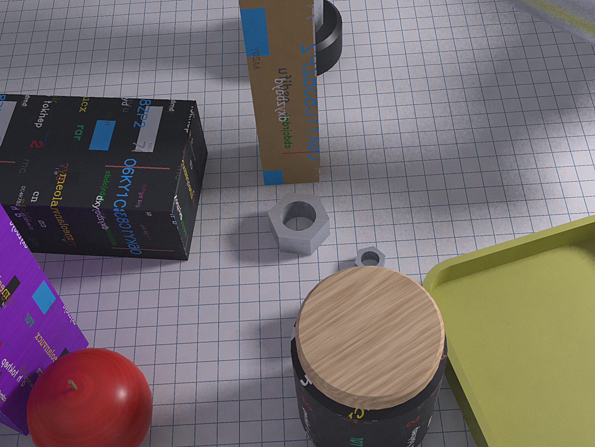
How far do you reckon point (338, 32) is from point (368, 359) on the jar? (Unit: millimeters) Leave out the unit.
326
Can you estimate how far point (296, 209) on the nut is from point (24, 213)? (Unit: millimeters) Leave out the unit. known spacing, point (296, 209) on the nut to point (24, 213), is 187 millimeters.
187
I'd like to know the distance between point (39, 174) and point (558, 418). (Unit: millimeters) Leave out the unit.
371
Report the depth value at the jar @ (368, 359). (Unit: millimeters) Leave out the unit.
407
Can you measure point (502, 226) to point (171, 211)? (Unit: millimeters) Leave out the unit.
235
